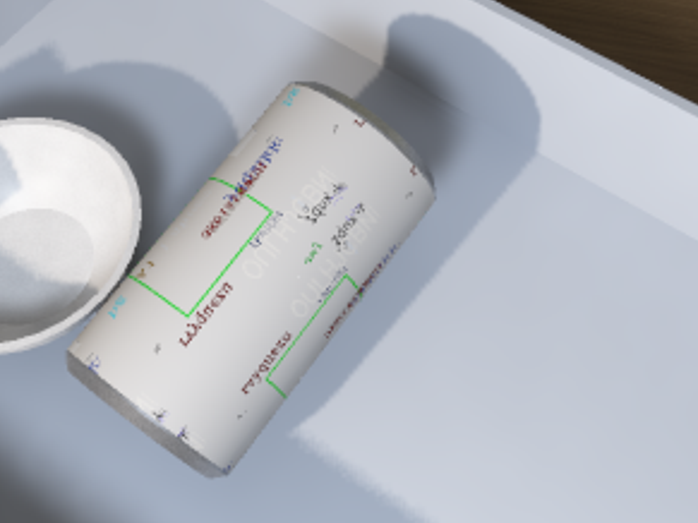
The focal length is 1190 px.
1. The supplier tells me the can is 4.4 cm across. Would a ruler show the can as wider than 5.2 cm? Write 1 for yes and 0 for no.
0
